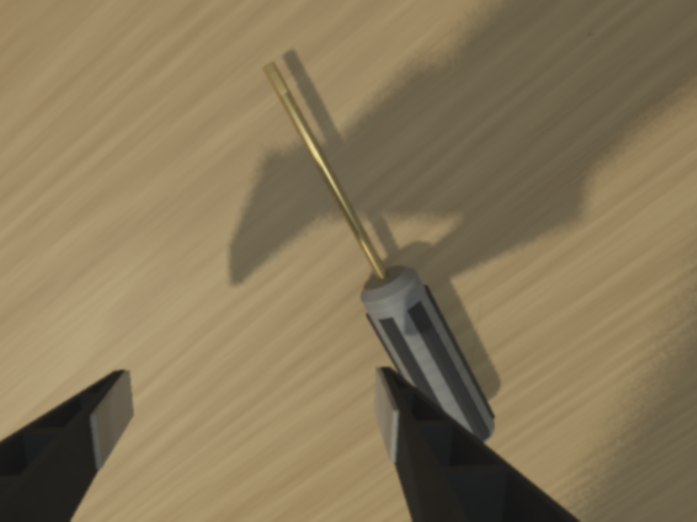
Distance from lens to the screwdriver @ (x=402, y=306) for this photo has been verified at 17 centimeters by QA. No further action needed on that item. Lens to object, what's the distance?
17 centimeters

